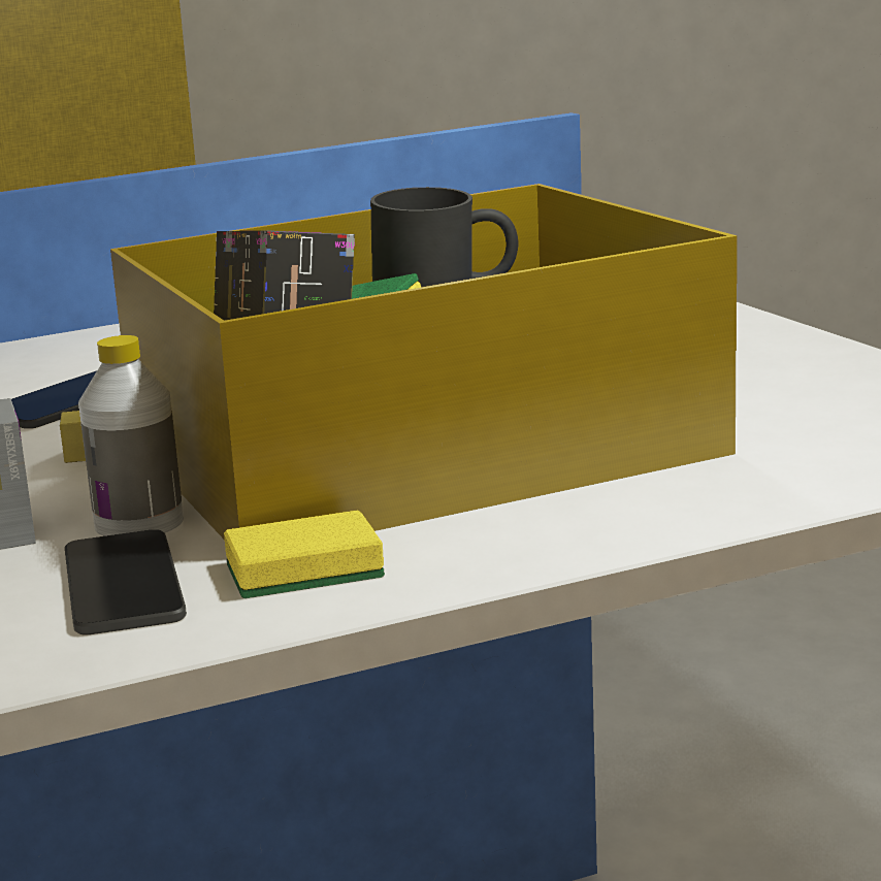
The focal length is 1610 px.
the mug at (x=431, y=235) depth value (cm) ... 124.6
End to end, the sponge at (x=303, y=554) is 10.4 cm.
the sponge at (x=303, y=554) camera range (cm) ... 105.7
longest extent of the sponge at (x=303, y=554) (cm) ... 10.4
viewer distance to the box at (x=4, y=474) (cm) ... 116.5
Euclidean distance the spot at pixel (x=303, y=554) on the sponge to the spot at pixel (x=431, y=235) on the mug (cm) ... 32.3
